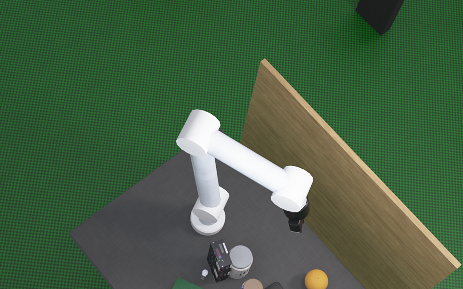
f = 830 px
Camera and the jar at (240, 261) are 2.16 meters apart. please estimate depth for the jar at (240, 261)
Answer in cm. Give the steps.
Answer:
Distance from the camera = 216.0 cm (from the question)
So the depth is 216.0 cm.
